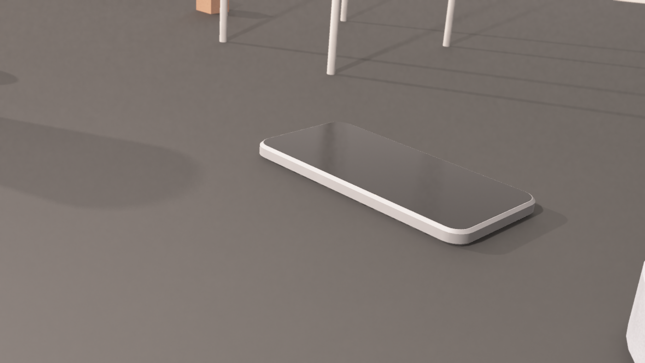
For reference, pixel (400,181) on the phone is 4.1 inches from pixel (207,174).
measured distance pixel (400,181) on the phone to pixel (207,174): 4.1 inches.
